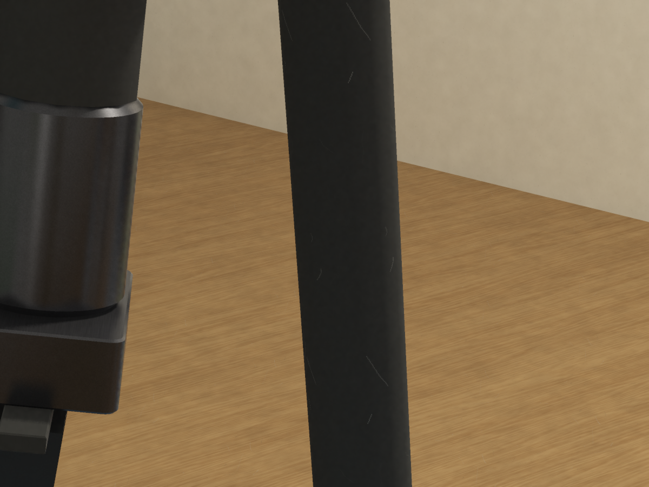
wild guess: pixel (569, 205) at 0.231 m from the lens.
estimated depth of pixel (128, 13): 0.675 m
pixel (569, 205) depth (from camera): 4.762 m
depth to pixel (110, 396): 0.683 m
